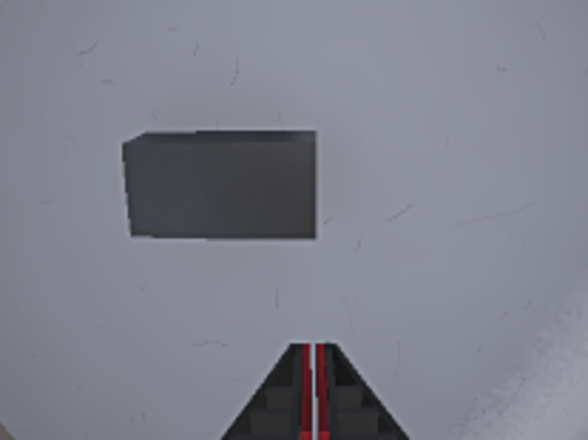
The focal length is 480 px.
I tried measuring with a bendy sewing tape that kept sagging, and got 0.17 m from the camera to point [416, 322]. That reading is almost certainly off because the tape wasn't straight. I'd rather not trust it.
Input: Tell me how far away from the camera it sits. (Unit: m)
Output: 0.151
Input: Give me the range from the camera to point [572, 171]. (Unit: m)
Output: 0.132
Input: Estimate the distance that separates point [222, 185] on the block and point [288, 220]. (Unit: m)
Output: 0.018
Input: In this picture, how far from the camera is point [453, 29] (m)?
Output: 0.121
